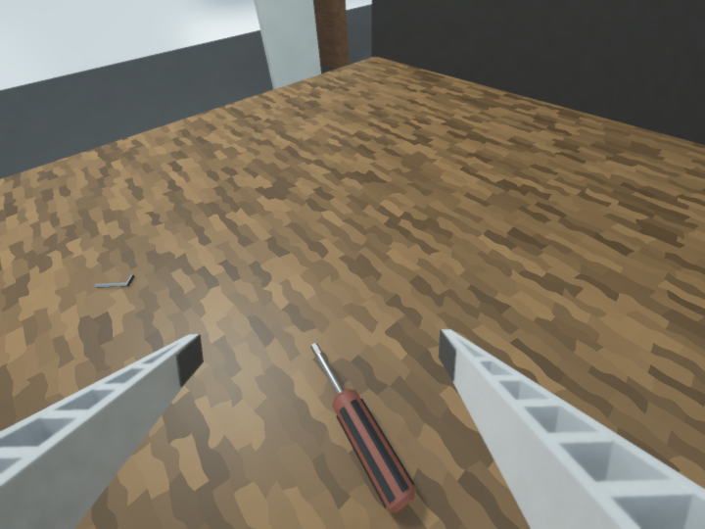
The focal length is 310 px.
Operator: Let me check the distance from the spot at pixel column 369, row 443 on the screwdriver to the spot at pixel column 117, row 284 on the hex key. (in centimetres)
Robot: 28.1 cm
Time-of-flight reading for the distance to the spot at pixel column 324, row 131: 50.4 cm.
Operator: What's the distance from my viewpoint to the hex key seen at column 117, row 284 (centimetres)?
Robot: 30.1 cm
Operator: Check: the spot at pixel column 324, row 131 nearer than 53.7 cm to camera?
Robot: Yes
